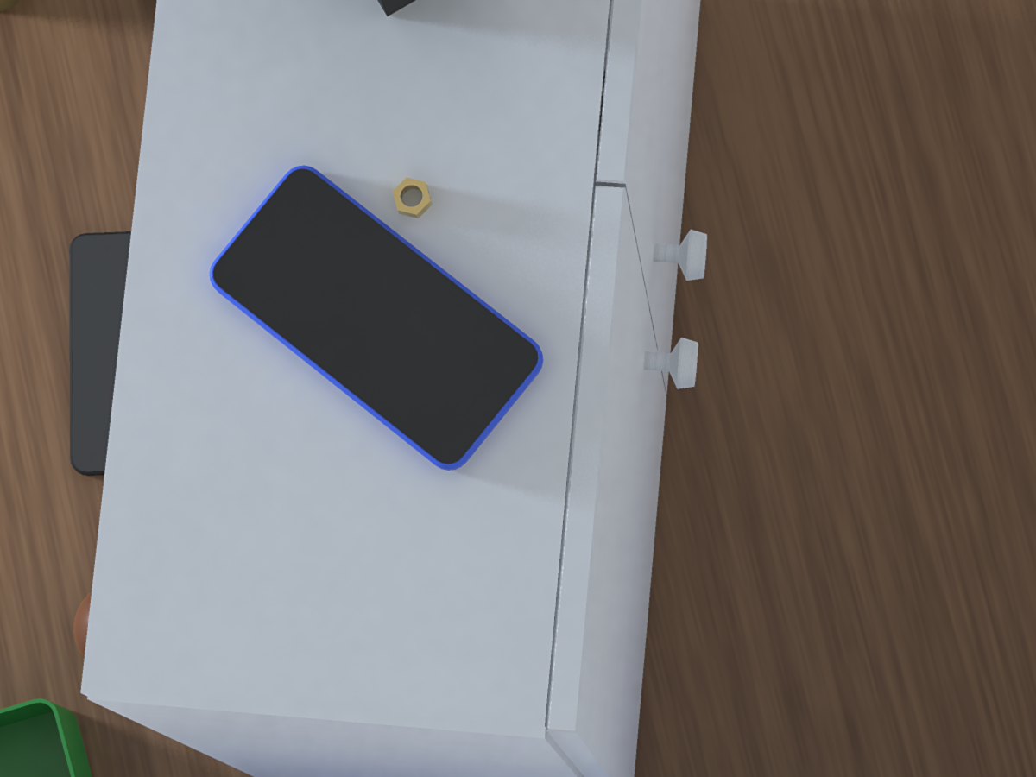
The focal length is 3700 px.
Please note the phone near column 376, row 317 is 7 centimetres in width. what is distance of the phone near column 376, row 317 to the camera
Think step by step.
Actual size = 7.0 cm (given)
Opposite edges: (327, 378), (425, 255)
Apparent size = √((425 - 327)² + (378 - 255)²) = 157 px
Distance = focal length × actual size / apparent size = 3700 × 7.0 / 157 = 165.0 cm
